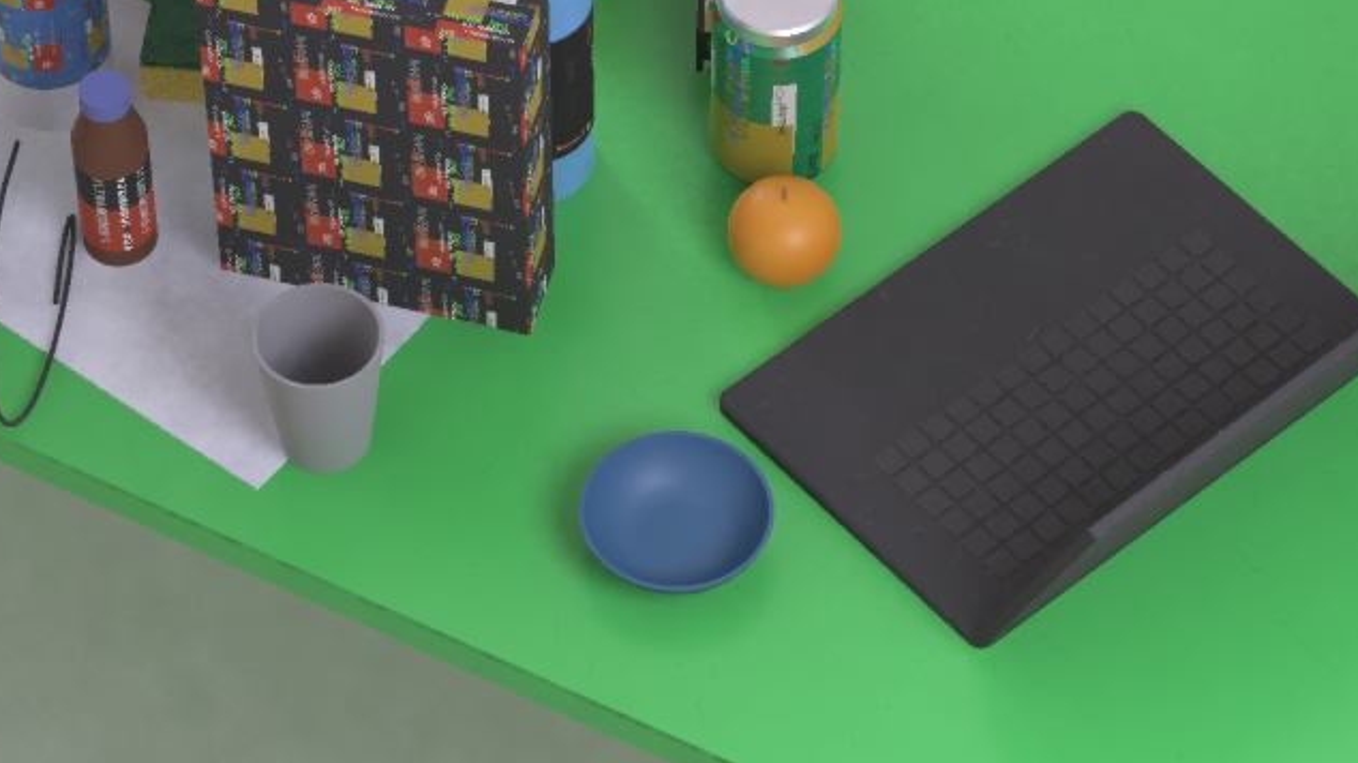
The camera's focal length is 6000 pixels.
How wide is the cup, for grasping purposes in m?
0.07 m
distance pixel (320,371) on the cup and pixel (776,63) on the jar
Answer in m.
0.32 m
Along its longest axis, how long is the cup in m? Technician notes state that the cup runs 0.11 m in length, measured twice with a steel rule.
0.11 m
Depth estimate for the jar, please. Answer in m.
3.62 m
